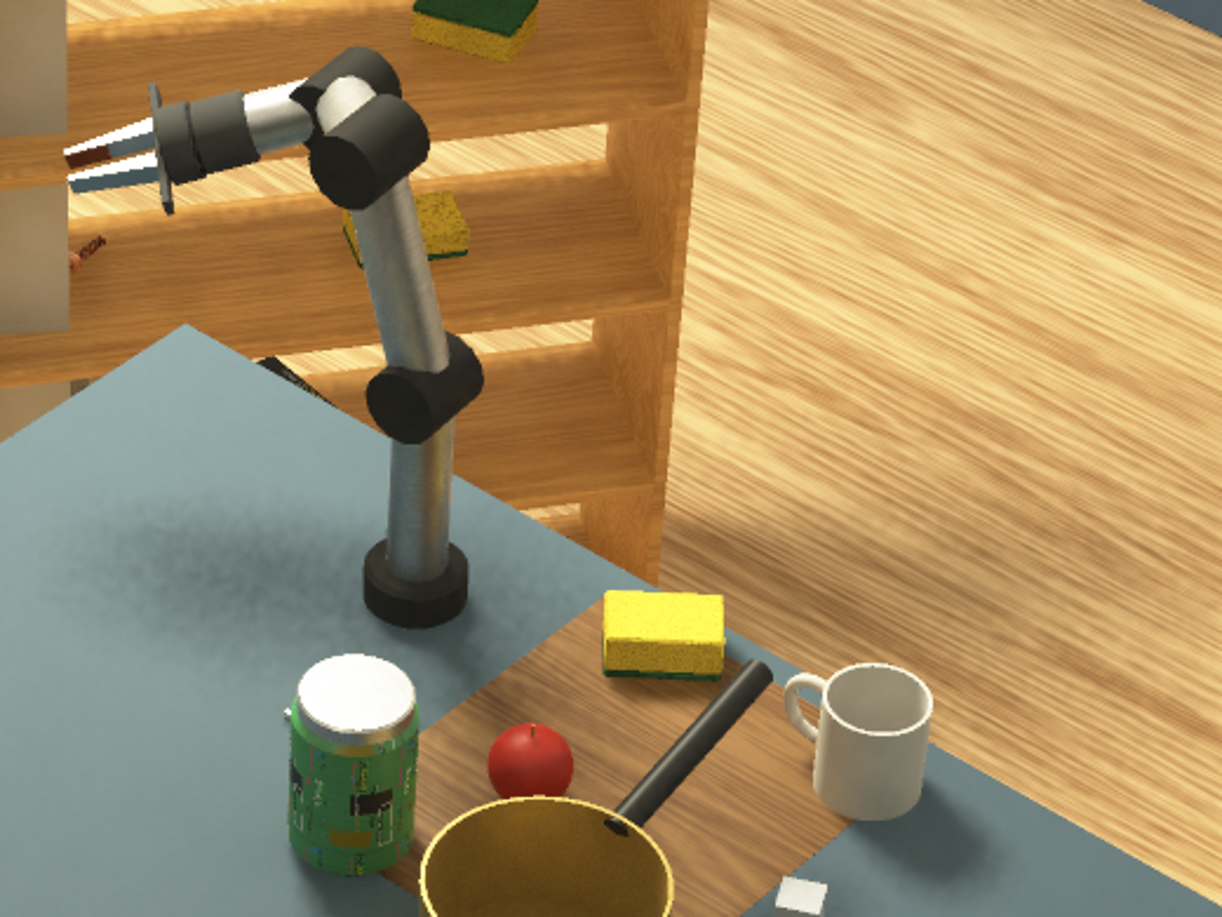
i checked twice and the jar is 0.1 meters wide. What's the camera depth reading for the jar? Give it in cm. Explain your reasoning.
Actual size = 10.0 cm, as given
Edges: (289, 762), (418, 768)
Size in pixels = sqrt((418 - 289)^2 + (768 - 762)^2) = 129 px
Focal length: about 5050 px
Depth = focal length * actual size / size in pixels = 5050 * 10.0 / 129 = 391.5 cm
